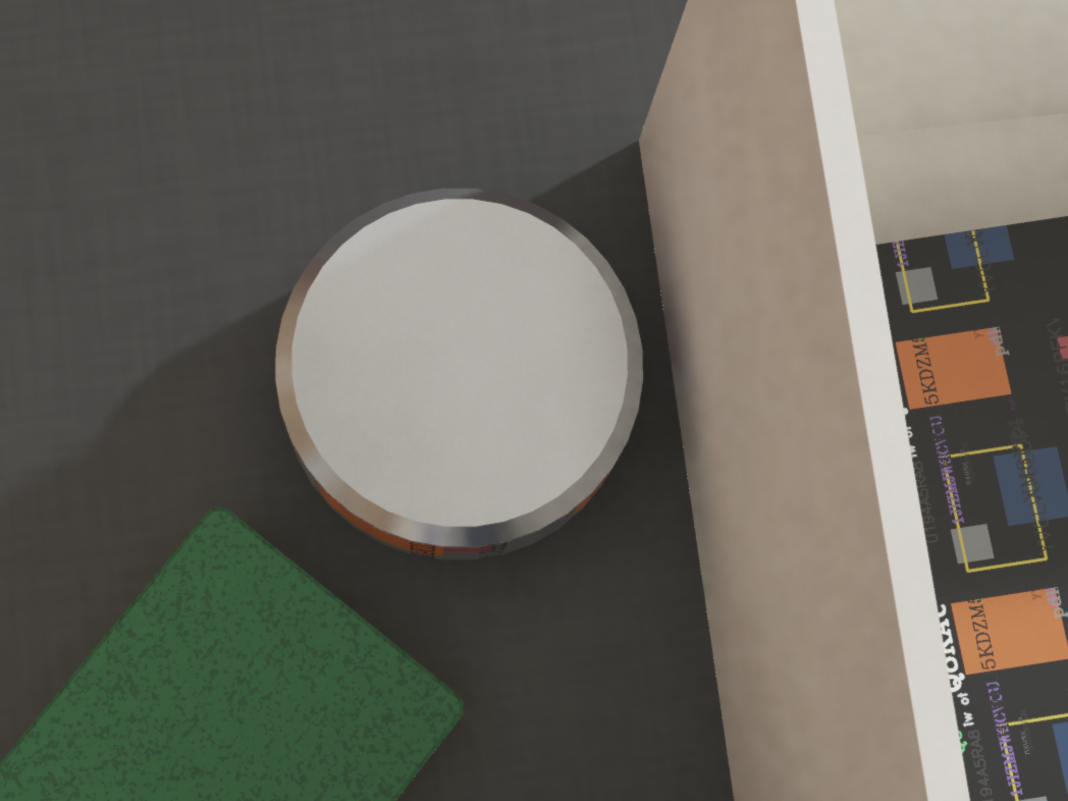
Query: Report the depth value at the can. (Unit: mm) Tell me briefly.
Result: Roughly 421 millimetres from the viewpoint.
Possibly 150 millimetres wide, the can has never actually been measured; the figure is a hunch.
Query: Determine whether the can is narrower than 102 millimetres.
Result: Yep.
